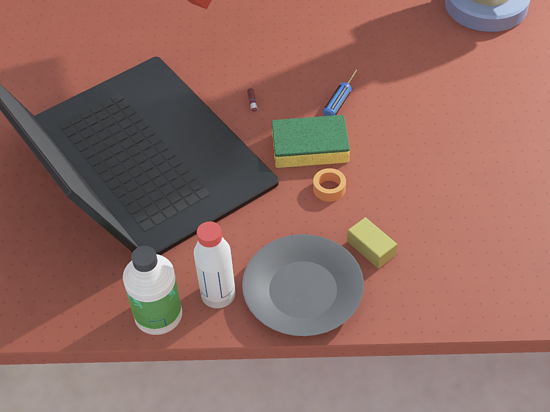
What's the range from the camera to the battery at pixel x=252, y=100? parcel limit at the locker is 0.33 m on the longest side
1.417 m or so.
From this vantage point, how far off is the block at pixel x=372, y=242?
1.216 m or so.
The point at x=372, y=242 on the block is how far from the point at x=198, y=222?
Roughly 0.246 m in a straight line.
